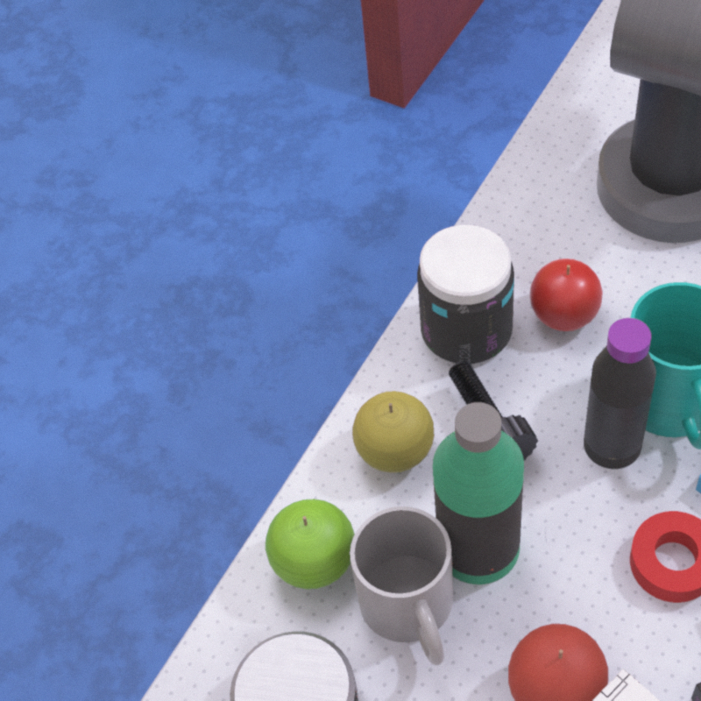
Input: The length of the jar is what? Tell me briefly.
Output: The overall length of the jar works out to 11 centimeters.
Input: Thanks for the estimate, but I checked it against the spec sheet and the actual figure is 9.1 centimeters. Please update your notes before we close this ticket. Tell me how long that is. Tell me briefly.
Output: Along its longest axis, the jar measures 9.1 centimeters.
